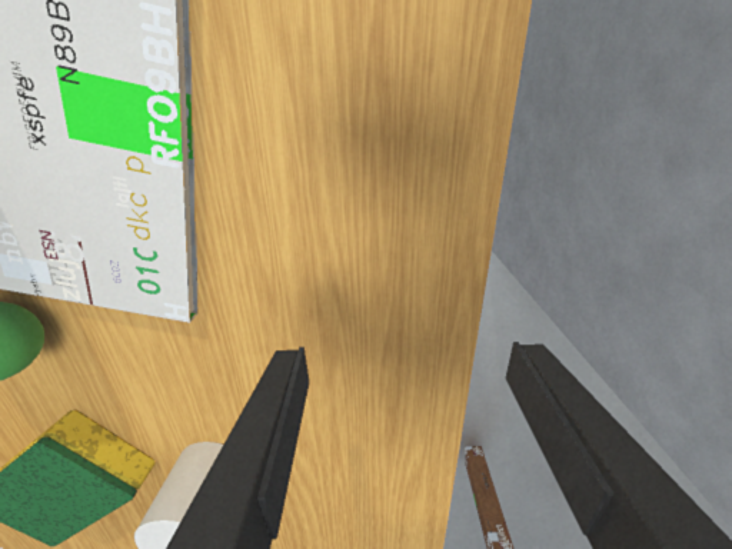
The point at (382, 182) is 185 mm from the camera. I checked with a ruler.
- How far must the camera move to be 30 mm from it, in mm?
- 155 mm
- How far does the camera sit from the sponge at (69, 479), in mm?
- around 257 mm
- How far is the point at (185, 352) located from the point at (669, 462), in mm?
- around 2925 mm
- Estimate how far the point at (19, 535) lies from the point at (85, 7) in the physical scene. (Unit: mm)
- around 525 mm
